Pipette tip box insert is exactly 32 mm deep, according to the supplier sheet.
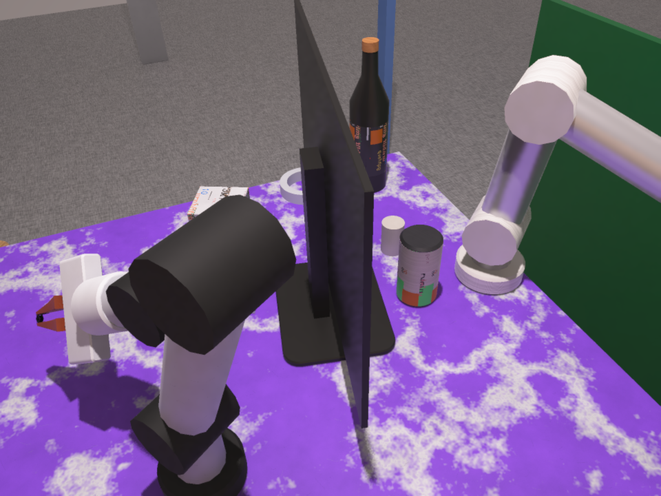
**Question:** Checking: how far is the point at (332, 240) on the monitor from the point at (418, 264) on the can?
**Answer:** roughly 183 mm

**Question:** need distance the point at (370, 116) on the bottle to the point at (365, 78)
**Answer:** About 70 mm apart.

